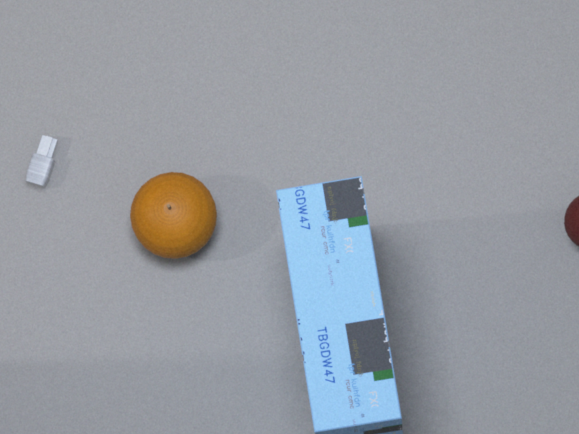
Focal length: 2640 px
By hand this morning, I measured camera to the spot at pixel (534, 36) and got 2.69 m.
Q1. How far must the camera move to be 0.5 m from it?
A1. It works out to 2.19 m.

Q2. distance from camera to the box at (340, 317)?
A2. 2.38 m.

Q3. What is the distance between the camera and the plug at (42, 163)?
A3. That's 2.67 m.

